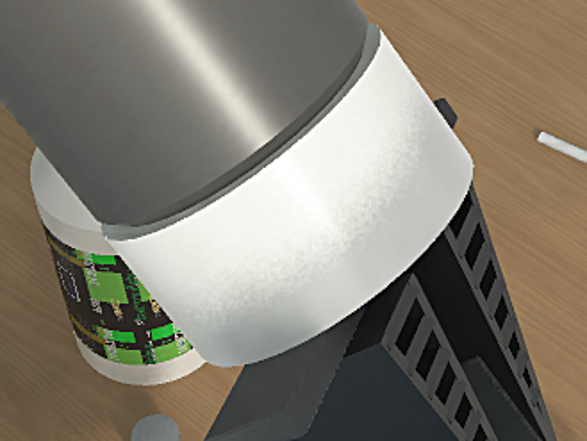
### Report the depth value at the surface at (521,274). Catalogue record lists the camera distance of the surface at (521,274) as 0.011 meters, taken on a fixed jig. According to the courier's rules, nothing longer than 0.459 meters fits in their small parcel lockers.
About 0.832 meters, going by the photo. Is 0.011 meters a typo?

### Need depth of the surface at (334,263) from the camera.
About 0.326 meters.

